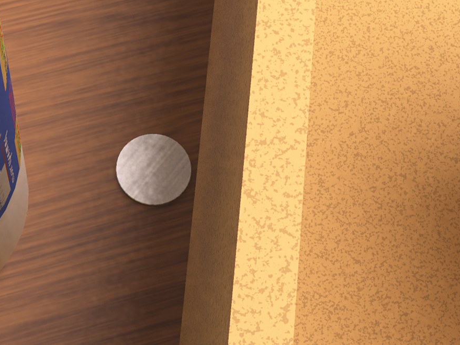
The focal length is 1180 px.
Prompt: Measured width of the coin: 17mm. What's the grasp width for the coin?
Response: 17mm

